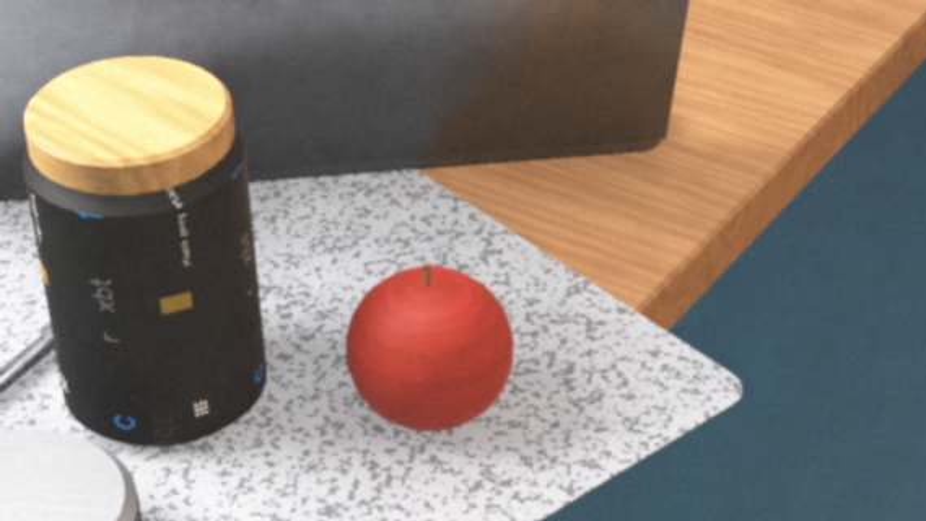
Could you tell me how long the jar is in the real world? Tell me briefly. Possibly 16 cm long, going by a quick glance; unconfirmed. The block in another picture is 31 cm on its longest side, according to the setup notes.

The longest visible dimension of the jar is 14.2 cm.

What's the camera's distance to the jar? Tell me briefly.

The jar sits 73.9 cm from the camera.

